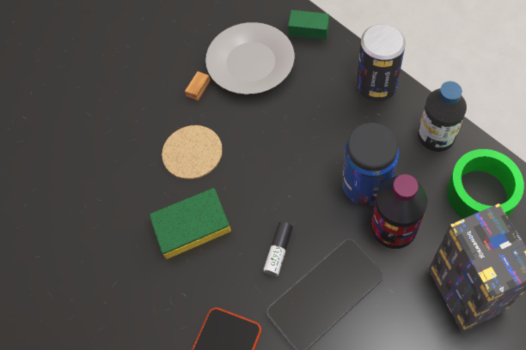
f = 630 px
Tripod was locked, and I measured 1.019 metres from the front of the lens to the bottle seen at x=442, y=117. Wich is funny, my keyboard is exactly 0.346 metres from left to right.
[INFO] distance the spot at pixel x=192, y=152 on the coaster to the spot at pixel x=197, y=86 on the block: 0.13 metres
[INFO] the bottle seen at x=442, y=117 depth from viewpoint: 1.019 metres
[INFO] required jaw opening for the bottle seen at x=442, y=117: 0.066 metres
